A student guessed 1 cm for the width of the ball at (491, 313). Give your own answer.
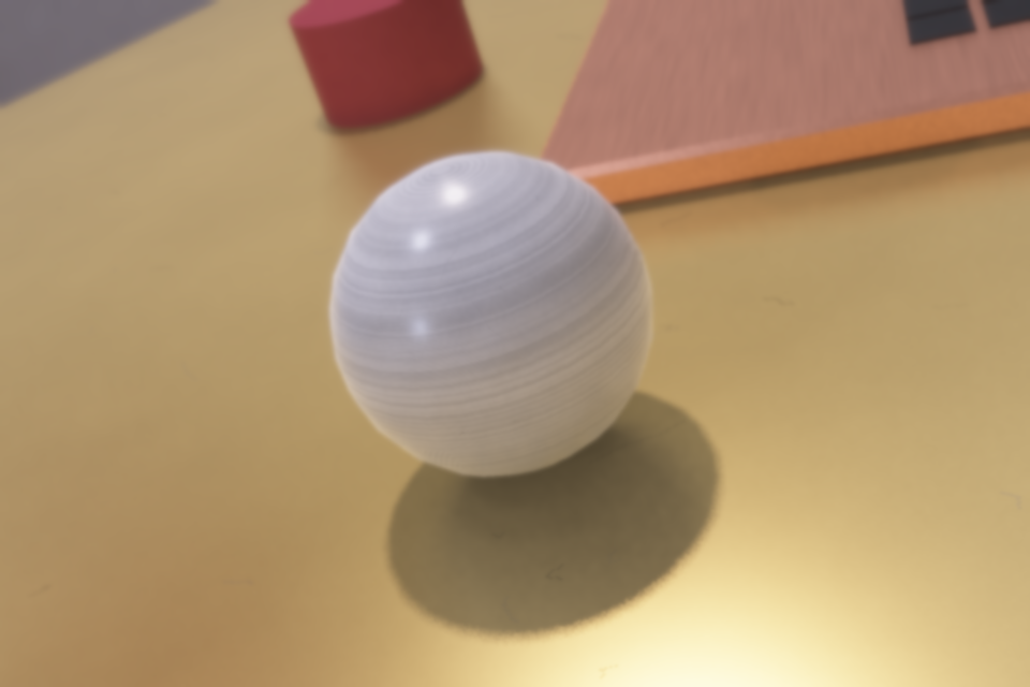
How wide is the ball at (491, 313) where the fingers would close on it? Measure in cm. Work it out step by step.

Depth ≈ 21.5 cm
Opposite edges: (353, 397), (629, 231)
Span in the image = √((629 − 353)² + (397 − 231)²) = 322 px
Focal length ≈ 1280 px
True span = depth × span in the image ÷ focal length = 21.5 × 322 ÷ 1280 = 5.4 cm
